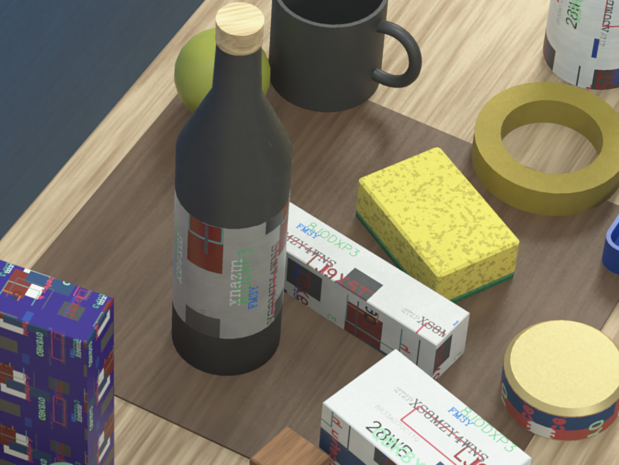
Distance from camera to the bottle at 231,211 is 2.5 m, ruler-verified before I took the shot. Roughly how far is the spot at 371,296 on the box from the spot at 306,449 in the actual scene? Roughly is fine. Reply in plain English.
Straight line: 0.2 m.

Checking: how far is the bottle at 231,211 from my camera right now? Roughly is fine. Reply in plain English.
I'll go with the given 2.5 m.

